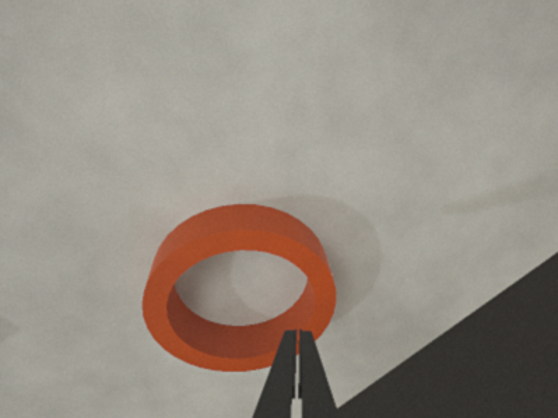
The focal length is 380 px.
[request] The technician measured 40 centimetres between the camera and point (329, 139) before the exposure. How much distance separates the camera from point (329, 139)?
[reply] 40 centimetres
